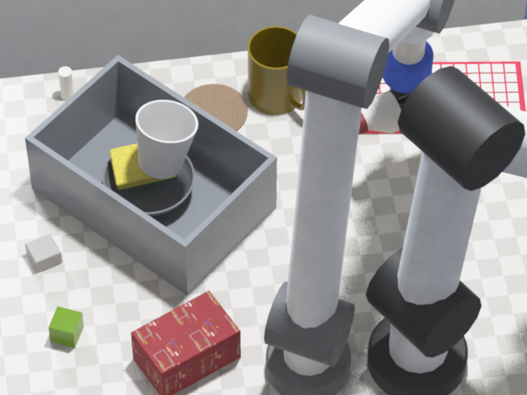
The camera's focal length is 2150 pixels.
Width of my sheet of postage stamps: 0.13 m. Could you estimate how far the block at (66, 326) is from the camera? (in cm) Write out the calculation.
Physical size ≈ 4.6 cm
Opposite edges: (50, 322), (81, 331)
Size in the image = √((81 - 50)² + (331 - 322)²) = 32 px
Distance from the camera = focal length × physical size / size in the image = 2150 × 4.6 / 32 = 309.1 cm
